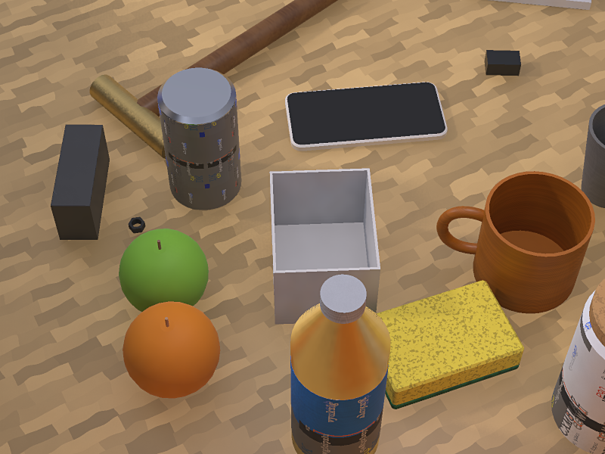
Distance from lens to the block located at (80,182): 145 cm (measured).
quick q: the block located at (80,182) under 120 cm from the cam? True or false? False.
